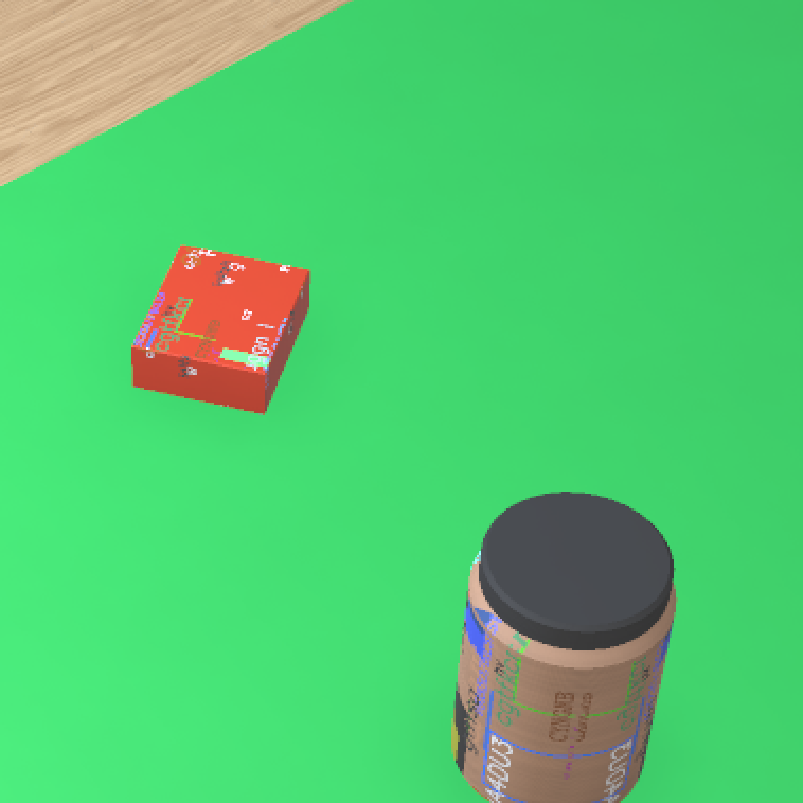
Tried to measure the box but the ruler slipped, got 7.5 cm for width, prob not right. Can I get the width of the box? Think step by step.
Depth ≈ 127.4 cm
Endpoints: (150, 313), (293, 343)
Span in the image = √((293 - 150)² + (343 - 313)²) = 146 px
Focal length ≈ 2520 px
True span = depth × span in the image / focal length = 127.4 × 146 / 2520 = 7.4 cm
